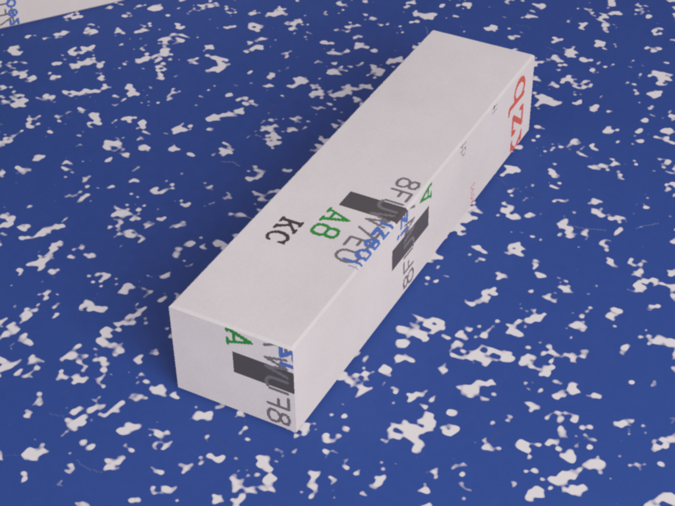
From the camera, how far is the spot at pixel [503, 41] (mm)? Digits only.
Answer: 603
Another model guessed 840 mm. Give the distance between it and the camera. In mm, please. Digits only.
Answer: 603
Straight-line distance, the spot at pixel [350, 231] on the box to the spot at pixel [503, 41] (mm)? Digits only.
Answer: 191
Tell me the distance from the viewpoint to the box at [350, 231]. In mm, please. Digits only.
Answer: 445
